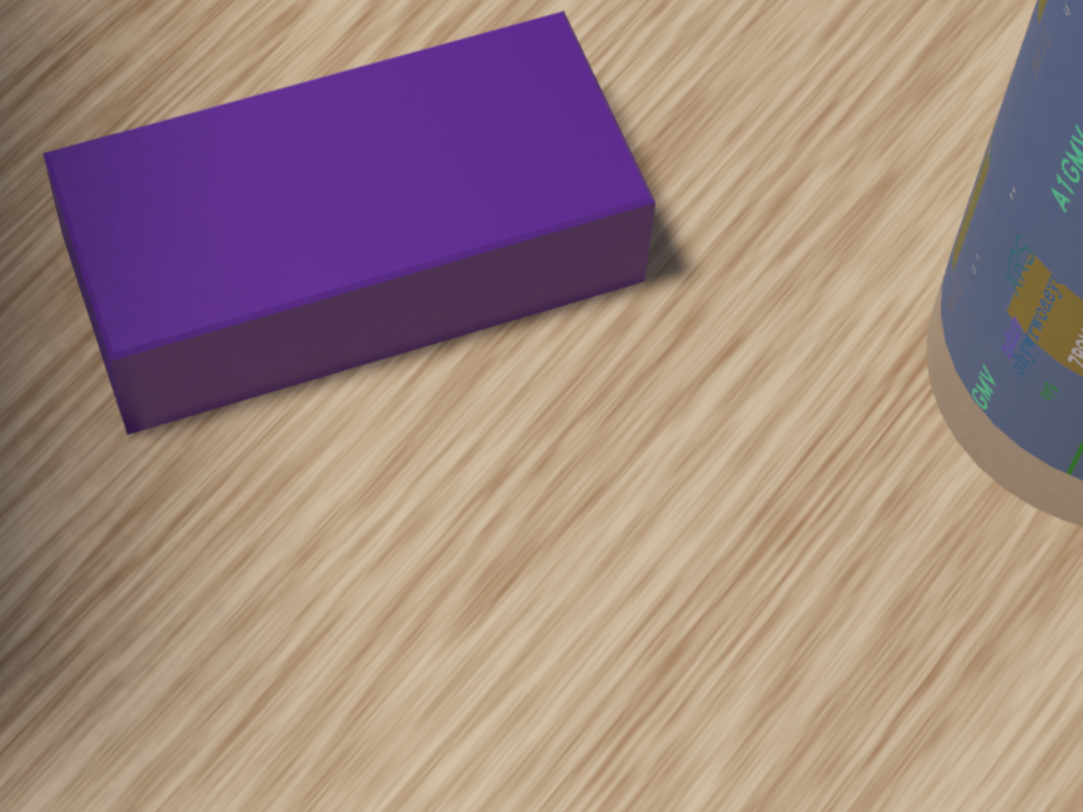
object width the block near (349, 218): 5 cm.
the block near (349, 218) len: 10 cm.
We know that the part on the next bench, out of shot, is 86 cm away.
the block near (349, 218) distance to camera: 42 cm.
